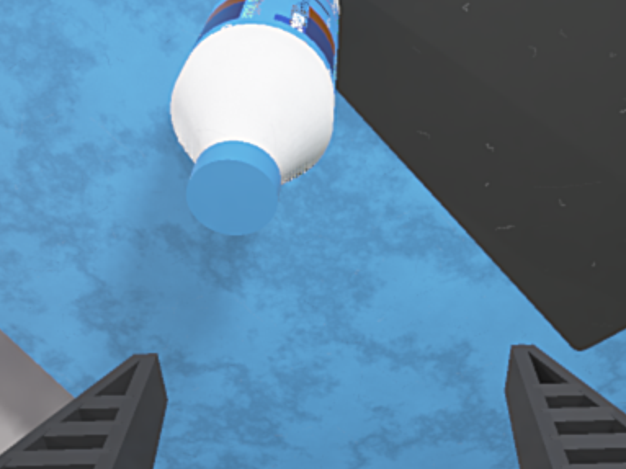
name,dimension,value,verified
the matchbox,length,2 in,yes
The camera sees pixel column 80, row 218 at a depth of 19 in.
